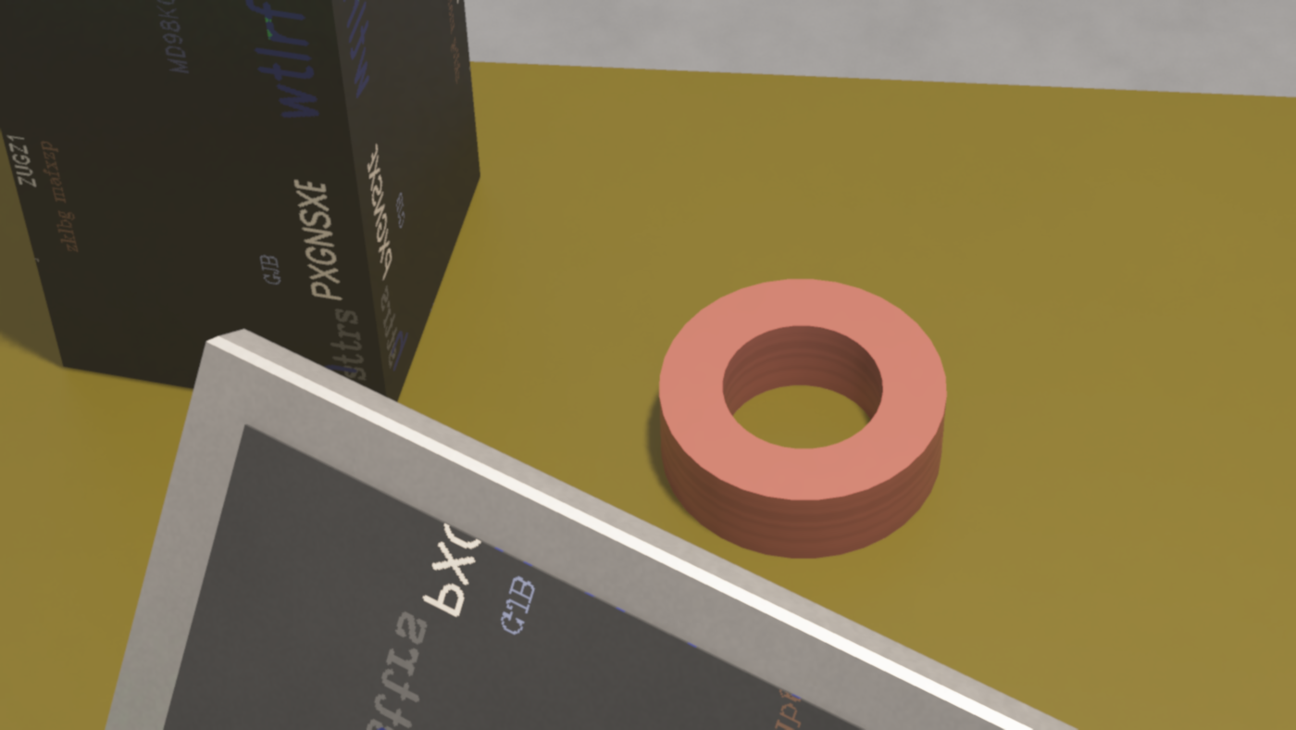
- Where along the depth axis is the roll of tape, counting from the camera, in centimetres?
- 58.4cm.
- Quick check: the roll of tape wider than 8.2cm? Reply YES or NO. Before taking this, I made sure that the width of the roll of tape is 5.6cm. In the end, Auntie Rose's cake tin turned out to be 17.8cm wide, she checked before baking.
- NO.
